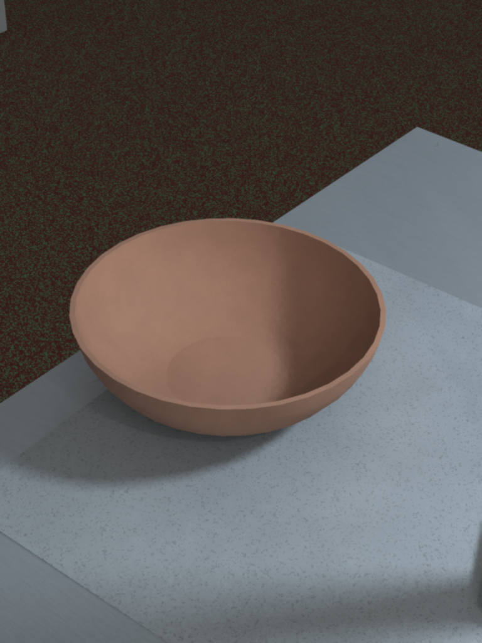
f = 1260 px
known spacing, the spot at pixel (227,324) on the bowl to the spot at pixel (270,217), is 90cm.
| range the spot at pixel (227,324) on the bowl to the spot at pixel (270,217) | 90cm |
